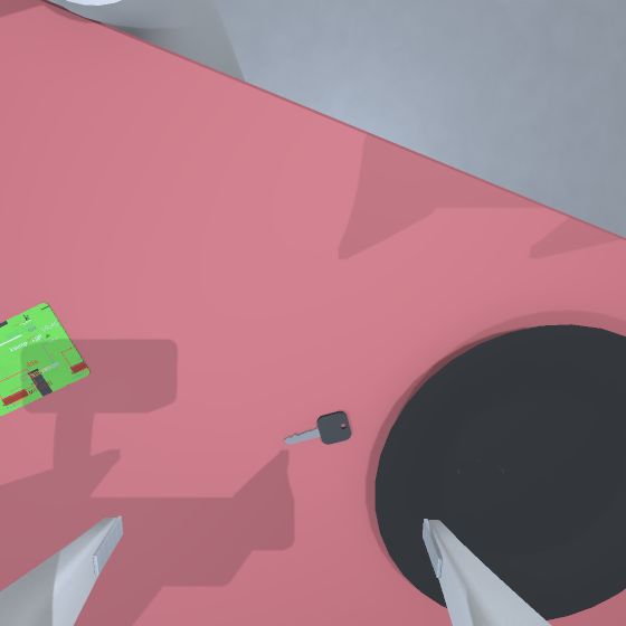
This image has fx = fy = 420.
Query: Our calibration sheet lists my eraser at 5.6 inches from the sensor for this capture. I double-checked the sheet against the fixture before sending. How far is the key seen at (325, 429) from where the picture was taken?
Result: 11.5 inches
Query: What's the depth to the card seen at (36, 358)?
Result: 10.8 inches
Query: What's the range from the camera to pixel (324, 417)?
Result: 11.4 inches
